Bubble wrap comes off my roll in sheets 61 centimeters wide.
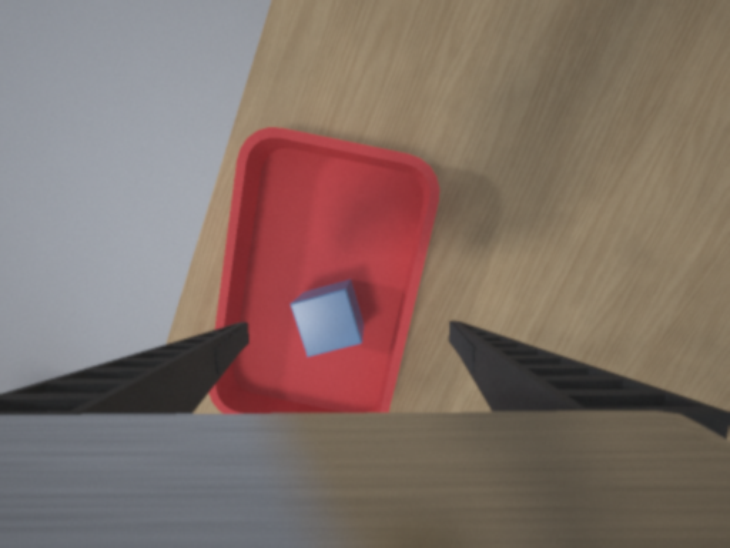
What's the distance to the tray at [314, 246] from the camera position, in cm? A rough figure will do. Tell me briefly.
24 centimeters.
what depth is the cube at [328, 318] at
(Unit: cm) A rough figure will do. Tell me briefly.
20 centimeters, roughly.
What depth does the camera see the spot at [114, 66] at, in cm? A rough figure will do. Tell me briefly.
Its depth is about 111 centimeters.
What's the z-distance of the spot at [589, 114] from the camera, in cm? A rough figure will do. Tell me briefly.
I'd say 22 centimeters.
